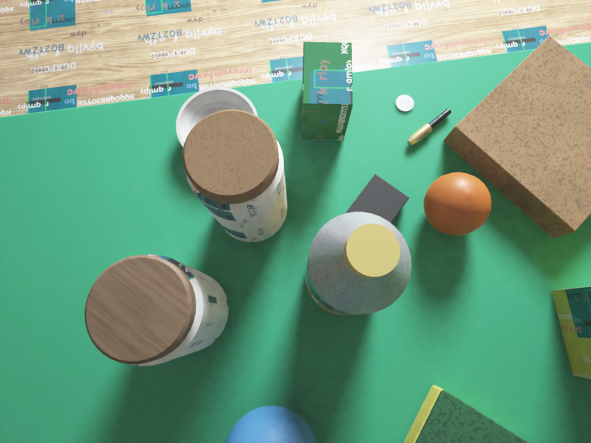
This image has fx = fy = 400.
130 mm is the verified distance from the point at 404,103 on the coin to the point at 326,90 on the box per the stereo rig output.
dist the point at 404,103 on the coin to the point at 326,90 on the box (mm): 130
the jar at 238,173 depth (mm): 288
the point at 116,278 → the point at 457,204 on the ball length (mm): 305
